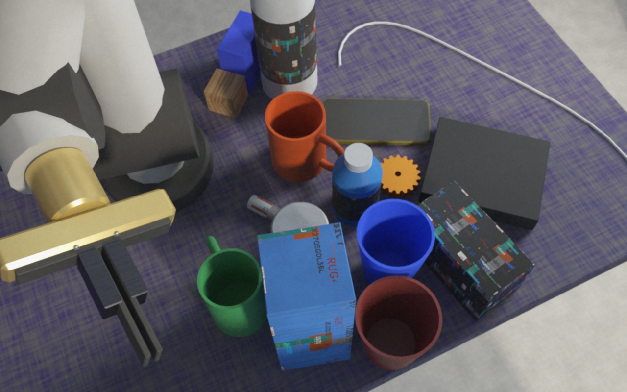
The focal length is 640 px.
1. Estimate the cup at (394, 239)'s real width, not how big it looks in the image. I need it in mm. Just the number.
84
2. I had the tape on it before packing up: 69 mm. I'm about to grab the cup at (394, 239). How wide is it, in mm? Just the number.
69
